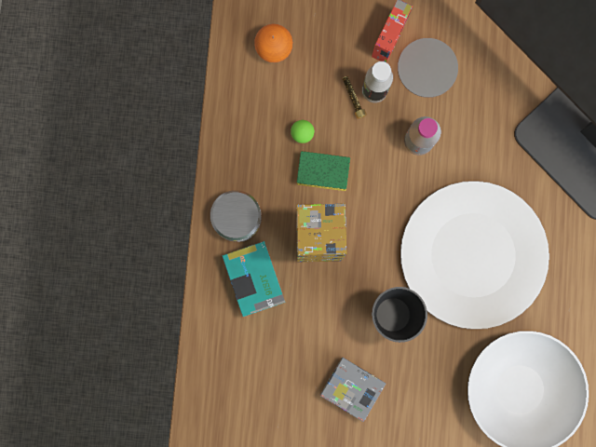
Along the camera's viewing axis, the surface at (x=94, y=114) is 258 centimetres out.
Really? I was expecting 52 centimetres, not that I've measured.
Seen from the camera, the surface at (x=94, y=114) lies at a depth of 258 centimetres.
